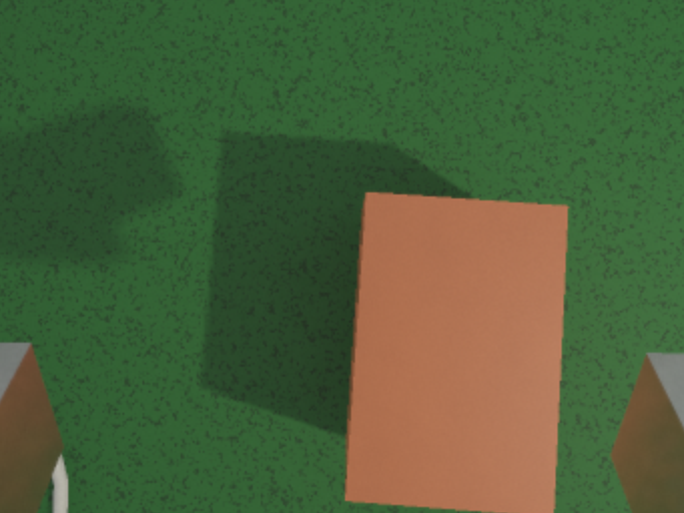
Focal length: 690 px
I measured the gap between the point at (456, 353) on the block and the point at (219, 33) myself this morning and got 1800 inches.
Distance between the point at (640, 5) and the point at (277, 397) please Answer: 7.6 inches
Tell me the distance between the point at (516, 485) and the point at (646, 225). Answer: 4.6 inches
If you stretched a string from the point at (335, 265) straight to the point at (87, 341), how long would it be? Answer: 3.7 inches
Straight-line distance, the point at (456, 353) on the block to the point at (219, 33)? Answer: About 5.8 inches, going by the photo. Is 1800 inches a typo?
